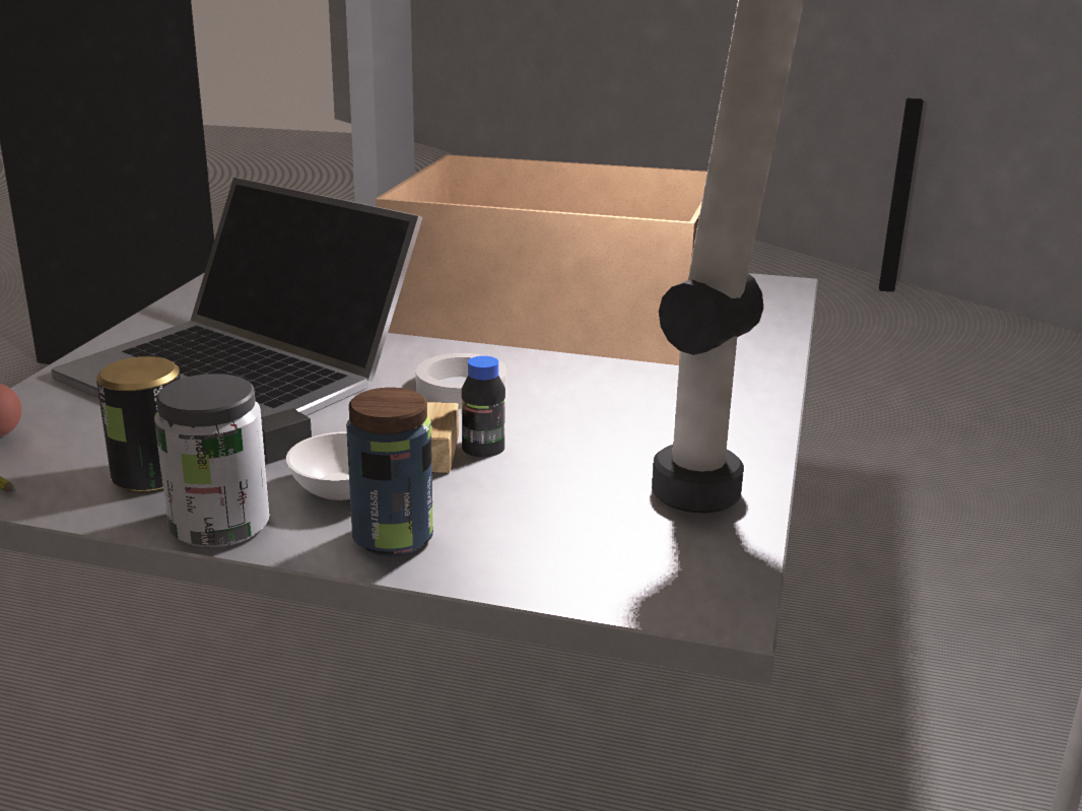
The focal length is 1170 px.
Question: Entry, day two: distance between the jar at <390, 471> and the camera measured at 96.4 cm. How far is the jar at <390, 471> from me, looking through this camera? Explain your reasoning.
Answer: Depth = 96.4 cm, as given
Answer: 96.4 cm
